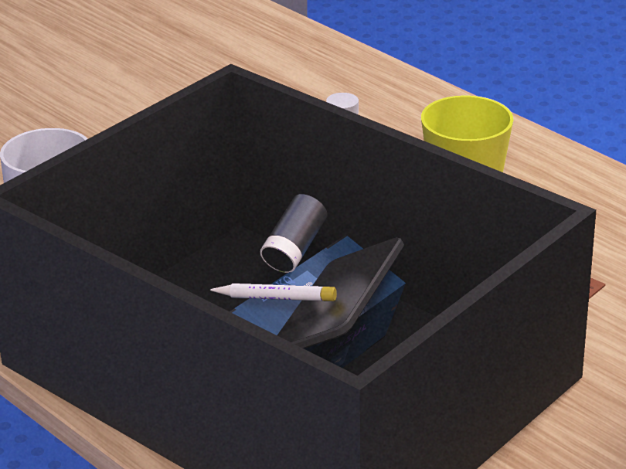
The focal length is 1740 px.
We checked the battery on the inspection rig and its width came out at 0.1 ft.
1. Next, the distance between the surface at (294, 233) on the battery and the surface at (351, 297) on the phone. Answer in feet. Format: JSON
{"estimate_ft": 0.4}
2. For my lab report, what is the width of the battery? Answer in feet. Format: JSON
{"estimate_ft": 0.1}
